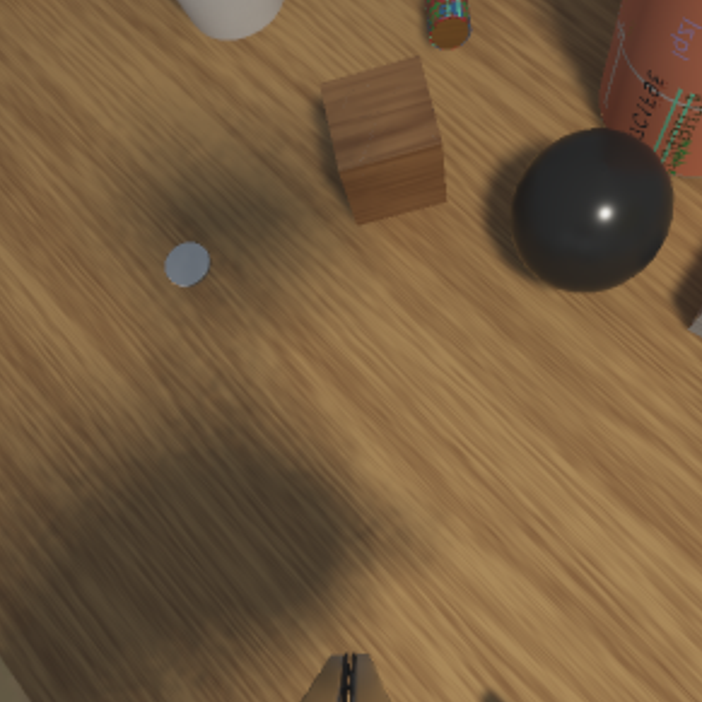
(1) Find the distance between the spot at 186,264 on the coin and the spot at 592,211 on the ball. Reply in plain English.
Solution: 17.2 centimeters or so.
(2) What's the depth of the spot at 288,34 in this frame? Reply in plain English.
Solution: 33.4 centimeters.
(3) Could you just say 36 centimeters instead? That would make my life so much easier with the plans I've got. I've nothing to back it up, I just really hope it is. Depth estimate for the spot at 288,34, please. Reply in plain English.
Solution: 33.4 centimeters.
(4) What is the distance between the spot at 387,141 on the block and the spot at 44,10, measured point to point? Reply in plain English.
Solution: Straight line: 22.2 centimeters.
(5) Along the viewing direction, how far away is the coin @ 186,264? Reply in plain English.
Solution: It's roughly 30.1 centimeters from the lens.
